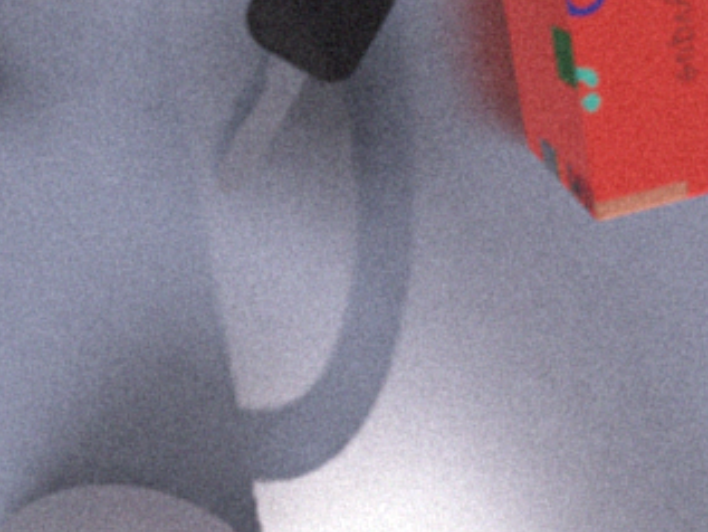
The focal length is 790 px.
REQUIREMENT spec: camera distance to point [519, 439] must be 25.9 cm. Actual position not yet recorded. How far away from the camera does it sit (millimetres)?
169 mm

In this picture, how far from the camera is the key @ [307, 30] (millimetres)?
133 mm

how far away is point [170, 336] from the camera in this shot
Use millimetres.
157 mm

